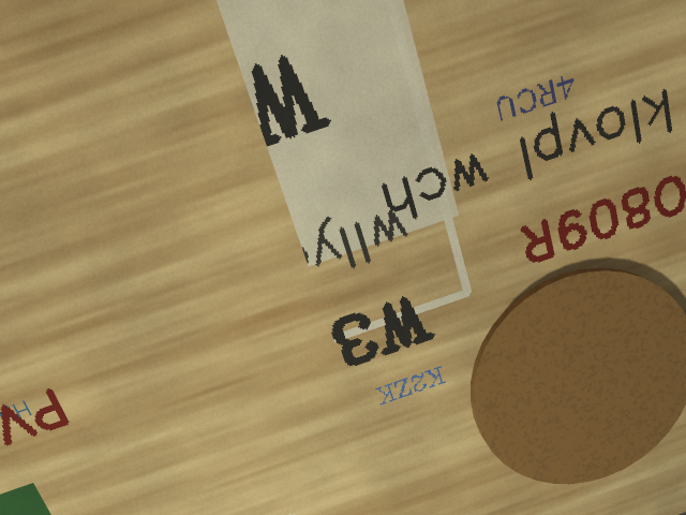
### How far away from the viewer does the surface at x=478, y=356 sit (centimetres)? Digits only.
25.7

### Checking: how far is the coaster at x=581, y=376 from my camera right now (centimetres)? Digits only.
26.3

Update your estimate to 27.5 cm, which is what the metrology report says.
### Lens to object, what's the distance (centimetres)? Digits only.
27.5

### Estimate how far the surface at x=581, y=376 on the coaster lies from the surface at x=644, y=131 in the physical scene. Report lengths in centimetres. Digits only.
10.4

